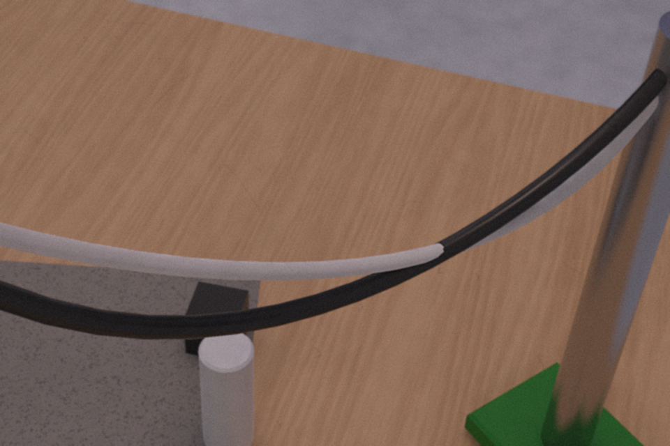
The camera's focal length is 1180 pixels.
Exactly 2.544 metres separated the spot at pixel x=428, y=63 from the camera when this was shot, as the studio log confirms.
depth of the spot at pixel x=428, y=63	2.544 metres
